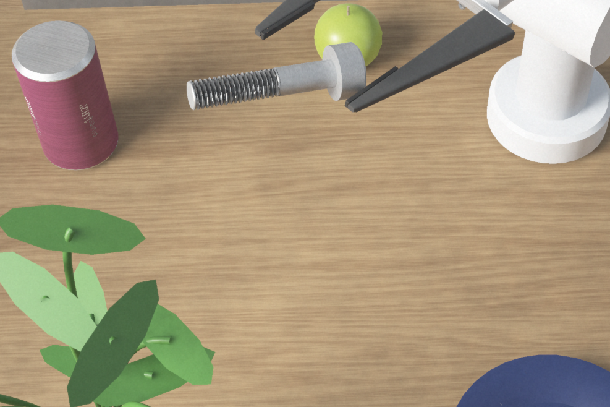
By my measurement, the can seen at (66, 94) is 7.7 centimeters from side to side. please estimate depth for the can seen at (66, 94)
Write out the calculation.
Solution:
True span ≈ 7.7 cm, as given
Edges: (28, 108), (104, 82)
Span in the image = √((104 − 28)² + (108 − 82)²) = 80 px
Focal length ≈ 1180 px
Distance = focal length × true span / span in the image = 1180 × 7.7 / 80 = 113.6 cm
